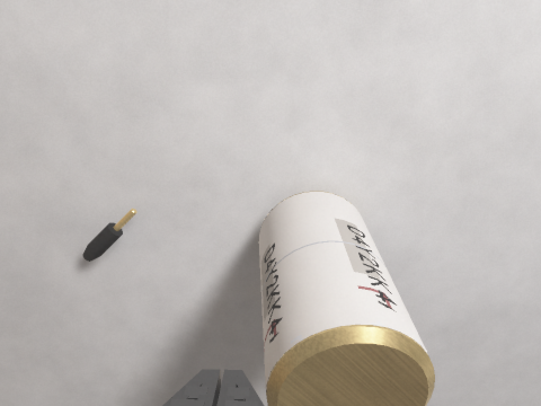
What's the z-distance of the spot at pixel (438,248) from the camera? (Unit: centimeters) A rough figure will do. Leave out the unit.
29
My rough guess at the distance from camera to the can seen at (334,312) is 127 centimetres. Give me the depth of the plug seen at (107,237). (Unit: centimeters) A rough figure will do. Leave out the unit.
26
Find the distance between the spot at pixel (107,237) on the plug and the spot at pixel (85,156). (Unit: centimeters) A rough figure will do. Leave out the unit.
5
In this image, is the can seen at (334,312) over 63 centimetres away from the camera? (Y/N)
N
